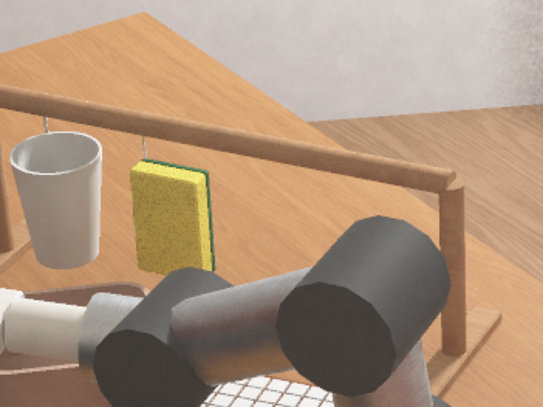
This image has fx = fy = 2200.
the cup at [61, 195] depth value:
208 centimetres
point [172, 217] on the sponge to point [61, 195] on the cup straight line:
11 centimetres
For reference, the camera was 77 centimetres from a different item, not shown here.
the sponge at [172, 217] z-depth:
208 centimetres
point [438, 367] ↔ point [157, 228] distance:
30 centimetres
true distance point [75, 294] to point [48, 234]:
8 centimetres
